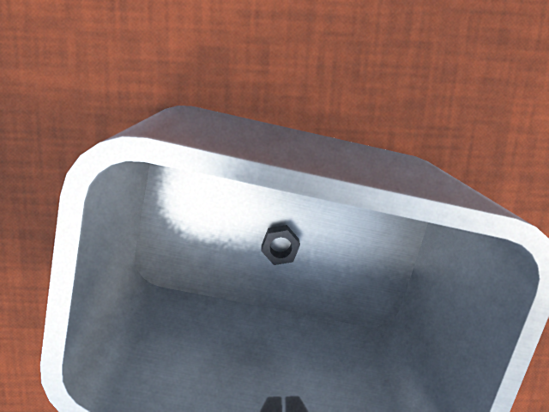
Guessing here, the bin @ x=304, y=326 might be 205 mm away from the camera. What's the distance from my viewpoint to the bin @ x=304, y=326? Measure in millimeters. approximately 198 mm
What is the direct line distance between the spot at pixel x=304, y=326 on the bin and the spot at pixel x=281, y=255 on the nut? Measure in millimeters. approximately 29 mm
